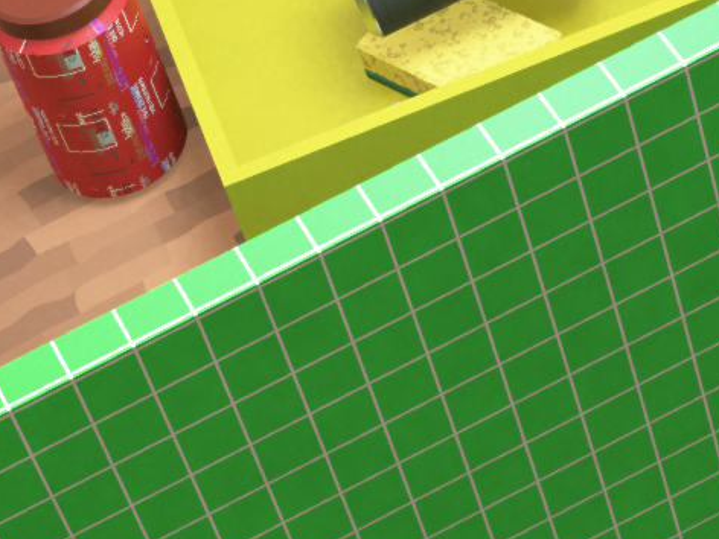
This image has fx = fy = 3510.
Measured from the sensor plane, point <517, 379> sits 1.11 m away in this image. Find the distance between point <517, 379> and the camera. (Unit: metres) 1.11 m
